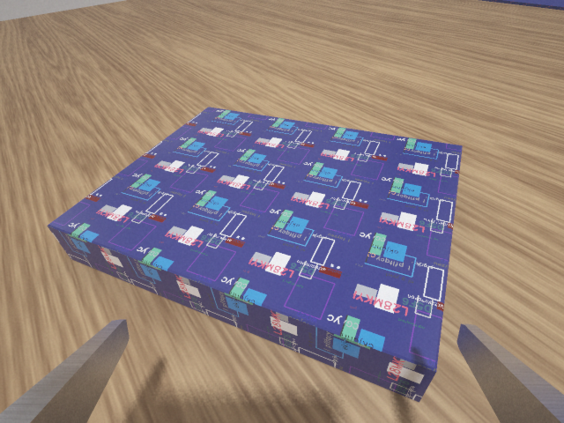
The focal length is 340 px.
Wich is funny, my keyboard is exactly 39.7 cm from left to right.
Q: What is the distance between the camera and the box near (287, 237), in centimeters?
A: 17.1 cm
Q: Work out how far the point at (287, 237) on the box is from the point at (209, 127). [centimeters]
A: 13.9 cm
